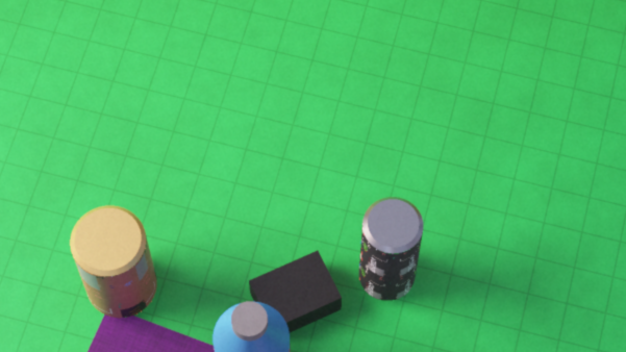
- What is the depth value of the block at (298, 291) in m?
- 1.52 m
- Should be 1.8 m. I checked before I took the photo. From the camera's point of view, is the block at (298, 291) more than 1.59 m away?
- Yes
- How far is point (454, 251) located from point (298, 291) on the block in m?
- 0.19 m
